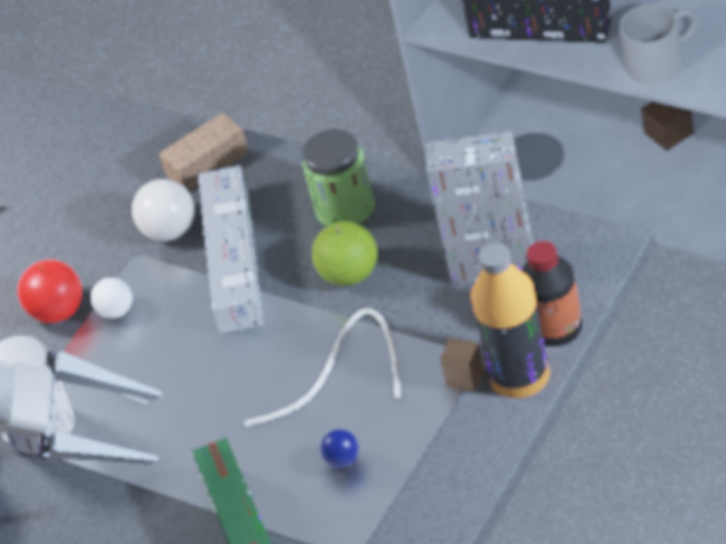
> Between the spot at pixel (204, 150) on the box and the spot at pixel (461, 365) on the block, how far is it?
I'd say 1.5 feet.
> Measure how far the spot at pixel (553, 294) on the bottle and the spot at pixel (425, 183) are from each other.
About 1 foot, straight-line.
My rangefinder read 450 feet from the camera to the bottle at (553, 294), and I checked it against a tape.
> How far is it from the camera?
It looks closer to 10.1 feet, so I'd double-check that 450 feet.
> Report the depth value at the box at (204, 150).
Its depth is about 11 feet.
